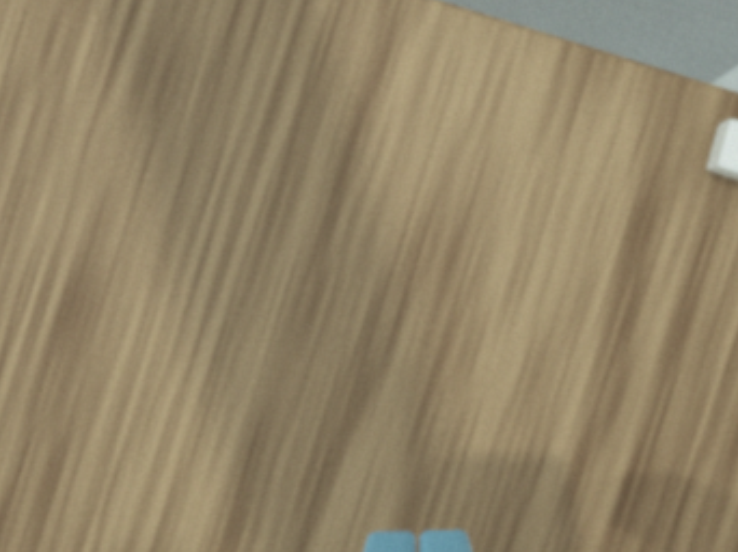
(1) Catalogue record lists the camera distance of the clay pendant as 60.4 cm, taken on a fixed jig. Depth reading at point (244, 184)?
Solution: About 18.4 cm.
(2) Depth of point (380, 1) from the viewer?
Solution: About 17.8 cm.
